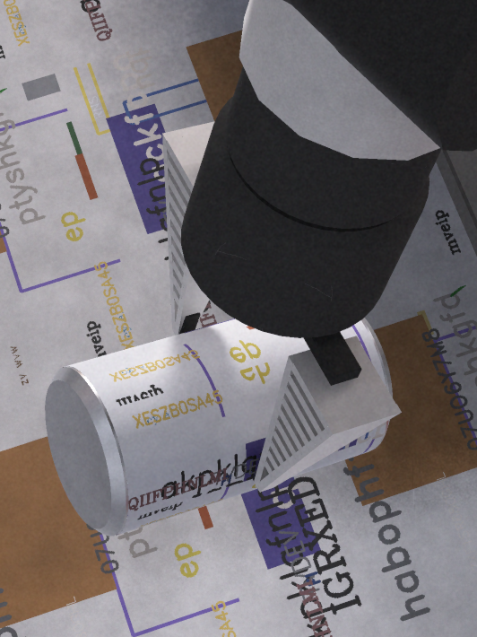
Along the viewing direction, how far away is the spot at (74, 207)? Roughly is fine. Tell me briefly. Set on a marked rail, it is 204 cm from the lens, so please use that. 204 cm, going by the figure you gave.
